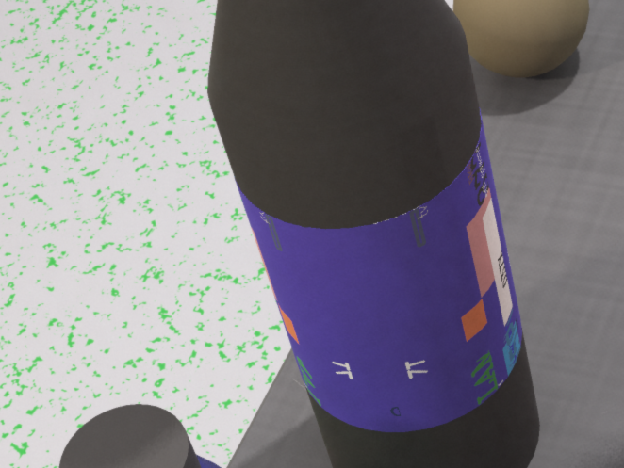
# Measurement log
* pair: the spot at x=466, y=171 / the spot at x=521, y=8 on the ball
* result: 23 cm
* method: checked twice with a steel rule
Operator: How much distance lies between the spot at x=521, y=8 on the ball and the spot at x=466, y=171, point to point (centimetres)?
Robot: It's 23 cm, as stated.
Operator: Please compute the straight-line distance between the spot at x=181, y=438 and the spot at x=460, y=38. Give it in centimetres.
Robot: 14.6 cm
